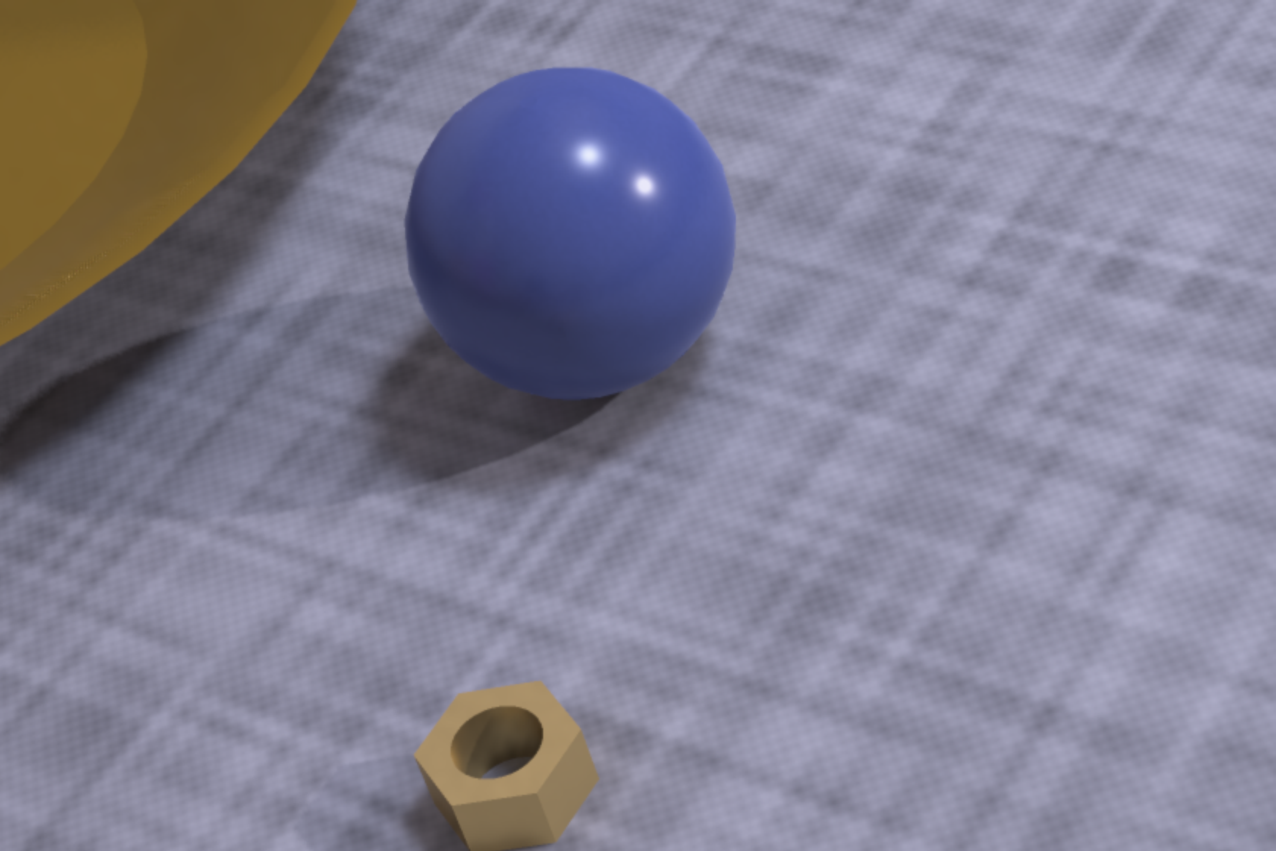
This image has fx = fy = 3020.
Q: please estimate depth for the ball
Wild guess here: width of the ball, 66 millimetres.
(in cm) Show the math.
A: True size ≈ 3.9 cm
Endpoints: (412, 192), (730, 272)
Size in pixels = √((730 - 412)² + (272 - 192)²) = 328 px
Distance = focal length · true size / size in pixels = 3020 · 3.9 / 328 = 35.9 cm
